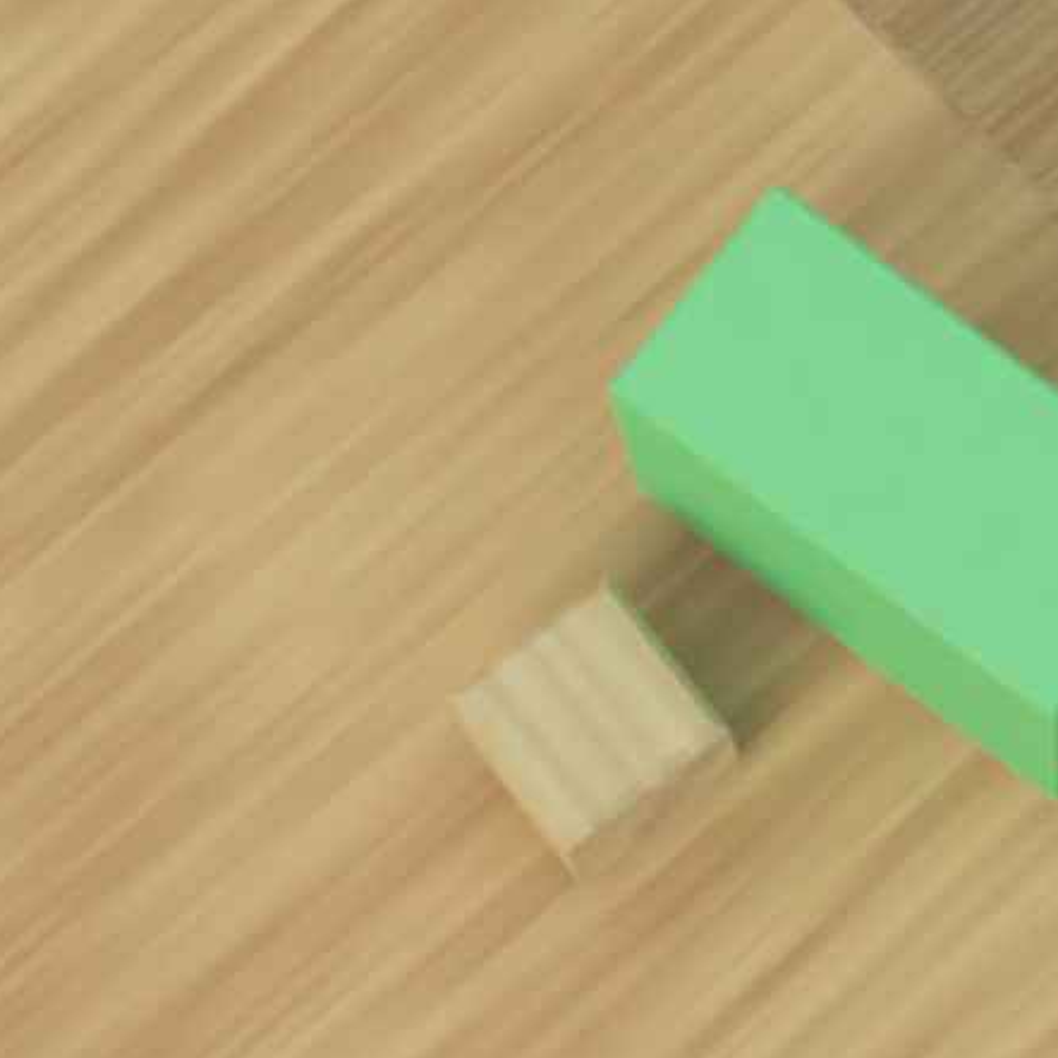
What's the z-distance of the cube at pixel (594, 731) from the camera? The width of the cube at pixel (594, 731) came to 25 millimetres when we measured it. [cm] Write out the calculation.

Physical size = 2.5 cm (as stated)
Edge pixels: (513, 792), (679, 666)
Size in the image = √((679 - 513)² + (792 - 666)²) = 208 px
Focal length ≈ 5640 px
Depth = focal length × physical size / size in the image = 5640 × 2.5 / 208 = 67.8 cm
